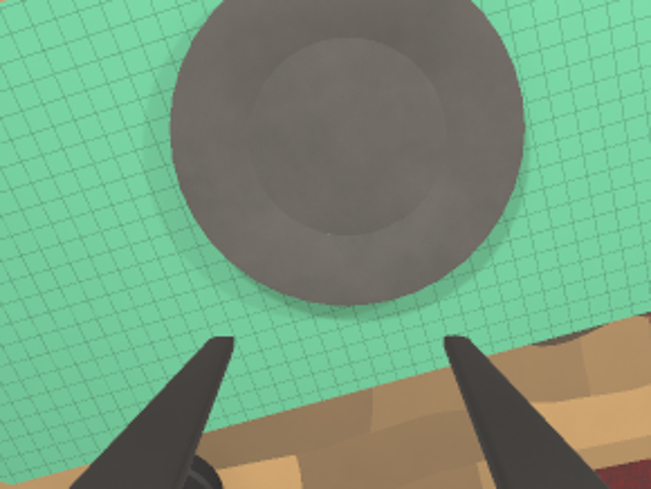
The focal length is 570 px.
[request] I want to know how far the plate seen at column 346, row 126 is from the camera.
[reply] I'd estimate 0.381 m.
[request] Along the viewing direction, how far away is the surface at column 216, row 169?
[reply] I'd say 0.386 m.
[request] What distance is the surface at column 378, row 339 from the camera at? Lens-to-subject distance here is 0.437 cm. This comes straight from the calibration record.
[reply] I think there's been a mix-up: it looks like 0.437 m, not 0.437 cm.
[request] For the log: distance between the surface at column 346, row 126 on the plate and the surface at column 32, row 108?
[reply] Roughly 0.212 m in a straight line.
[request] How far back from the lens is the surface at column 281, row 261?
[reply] Depth: 0.405 m.
